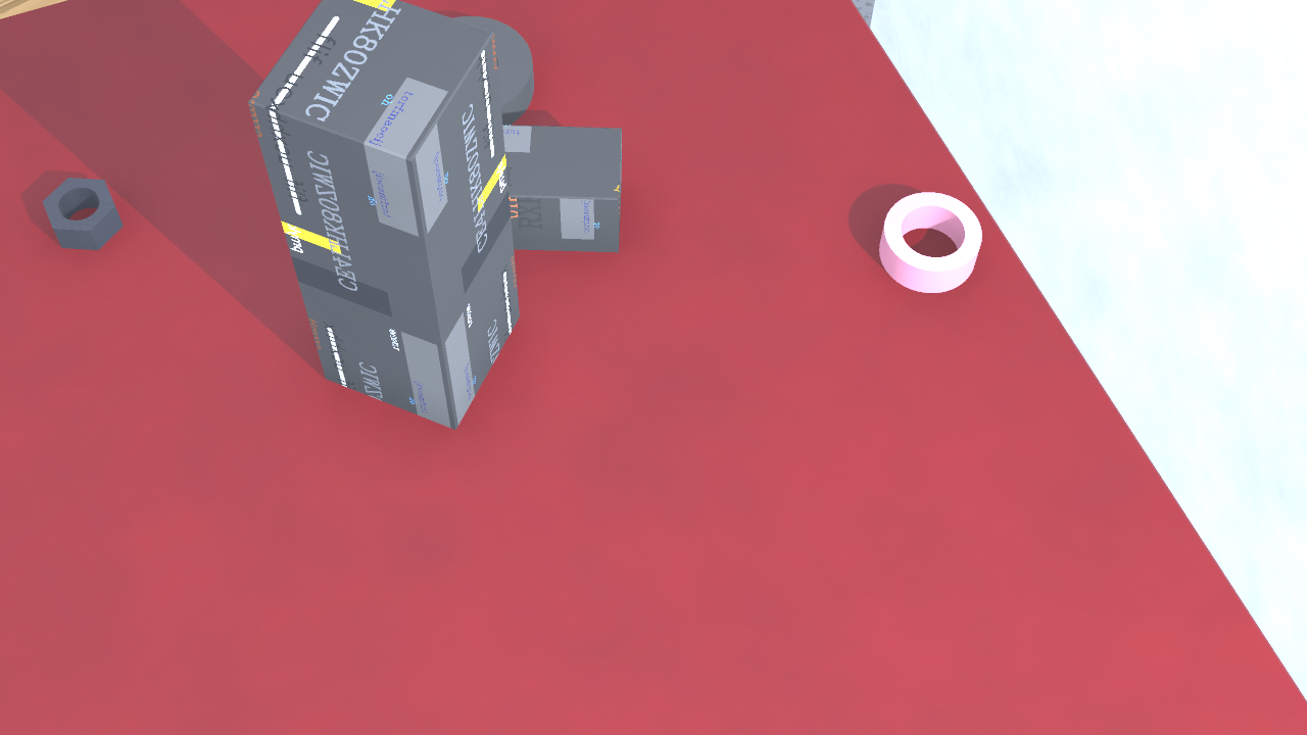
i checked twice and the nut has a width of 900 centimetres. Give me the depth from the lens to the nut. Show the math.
900 centimetres can't be right, so I'll go by the picture.
Physical size: about 3.2 cm
Edges: (52, 226), (112, 201)
Size in pixels = sqrt((112 - 52)^2 + (226 - 201)^2) = 65 px
Focal length: about 1720 px
Depth = focal length * physical size / size in pixels = 1720 * 3.2 / 65 = 84.7 cm
